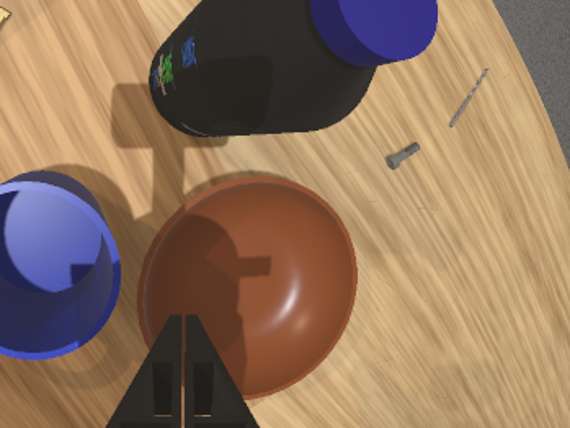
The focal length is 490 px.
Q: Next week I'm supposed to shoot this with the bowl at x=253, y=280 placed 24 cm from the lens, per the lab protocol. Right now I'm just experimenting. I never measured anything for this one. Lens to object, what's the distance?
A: 28 cm
